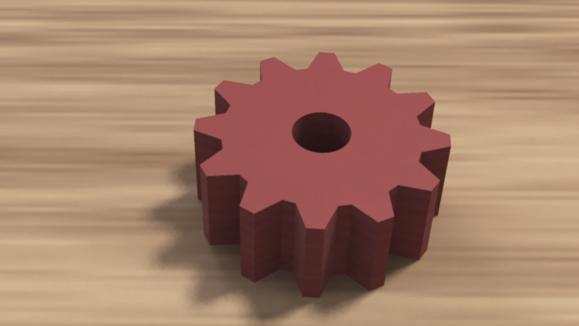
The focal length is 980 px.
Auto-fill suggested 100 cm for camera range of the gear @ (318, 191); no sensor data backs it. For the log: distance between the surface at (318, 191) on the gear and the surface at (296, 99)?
2.8 cm.
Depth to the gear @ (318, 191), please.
19.6 cm.
